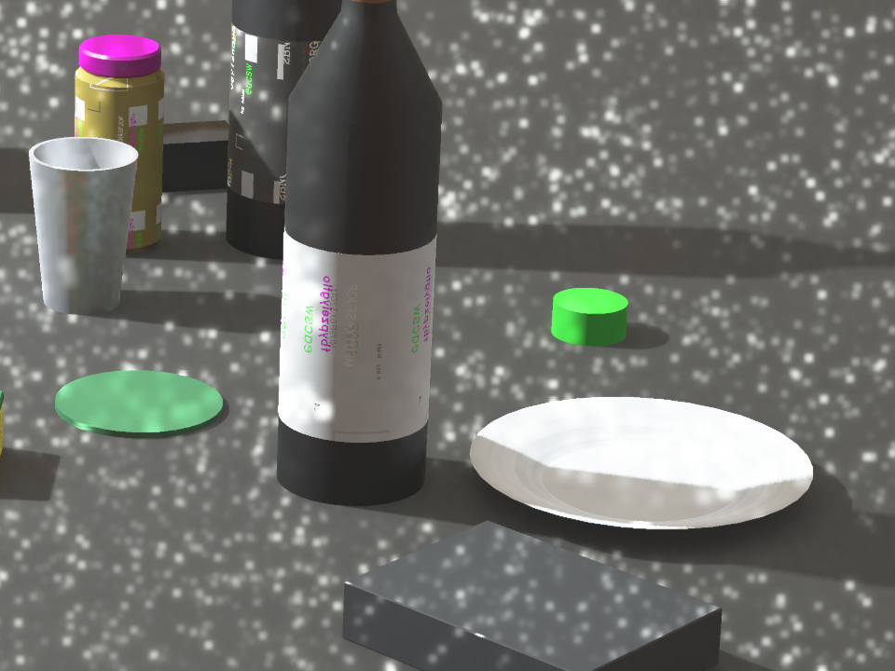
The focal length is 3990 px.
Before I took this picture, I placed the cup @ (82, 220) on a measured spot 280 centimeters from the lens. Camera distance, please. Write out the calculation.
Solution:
Depth ≈ 280.0 cm (your figure)
There's nothing to calculate: the depth is 280.0 cm.
